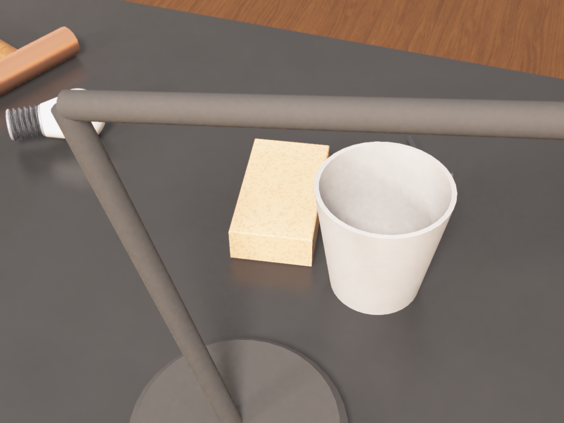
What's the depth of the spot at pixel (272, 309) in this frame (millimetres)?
517 mm
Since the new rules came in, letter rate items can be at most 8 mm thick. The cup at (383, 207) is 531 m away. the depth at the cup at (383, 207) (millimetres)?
Roughly 531 mm. The 531 m figure must have the wrong number or unit.
